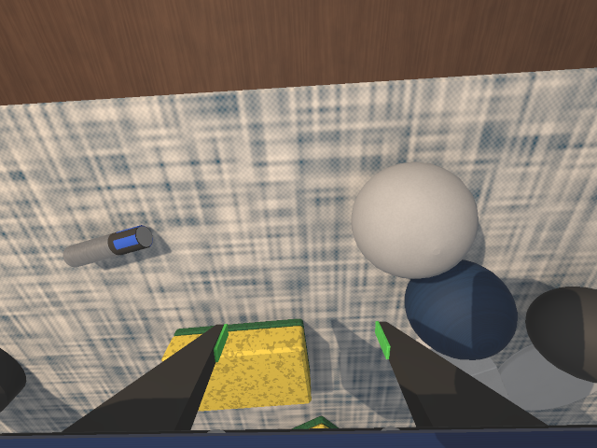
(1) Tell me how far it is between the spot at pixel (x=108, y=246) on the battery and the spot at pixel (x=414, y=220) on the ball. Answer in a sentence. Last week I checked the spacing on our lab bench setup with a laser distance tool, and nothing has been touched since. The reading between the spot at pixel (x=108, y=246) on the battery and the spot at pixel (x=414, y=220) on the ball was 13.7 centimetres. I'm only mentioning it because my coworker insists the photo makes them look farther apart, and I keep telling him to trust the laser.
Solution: Taking depth into account, the spot at pixel (x=108, y=246) on the battery and the spot at pixel (x=414, y=220) on the ball are 13.7 centimetres apart.
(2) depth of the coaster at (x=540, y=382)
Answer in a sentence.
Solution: The camera is separated from the coaster at (x=540, y=382) by 18.9 centimetres.
